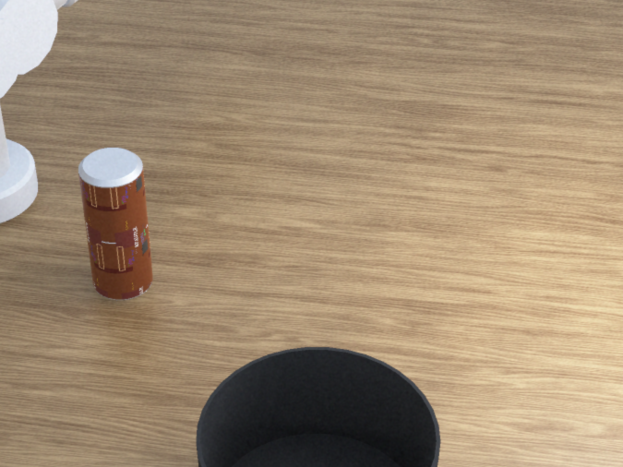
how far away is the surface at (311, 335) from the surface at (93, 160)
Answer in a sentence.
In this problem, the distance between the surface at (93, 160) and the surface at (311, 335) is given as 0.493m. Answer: I'll go with the given 0.493m.
